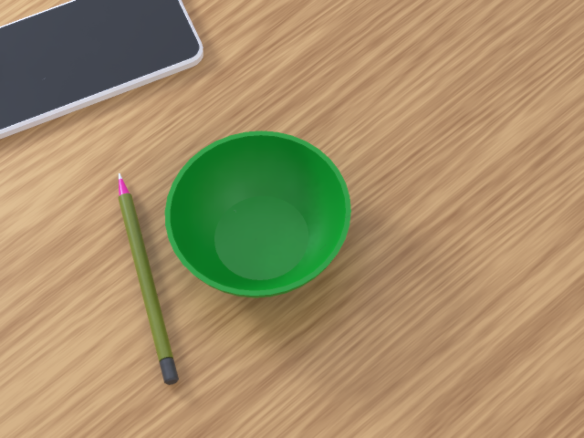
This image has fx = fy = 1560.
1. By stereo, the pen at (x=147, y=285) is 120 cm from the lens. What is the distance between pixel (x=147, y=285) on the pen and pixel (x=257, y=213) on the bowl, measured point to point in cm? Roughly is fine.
10 cm
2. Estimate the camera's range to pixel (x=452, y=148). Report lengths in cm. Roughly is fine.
126 cm
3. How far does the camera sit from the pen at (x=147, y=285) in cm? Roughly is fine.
120 cm
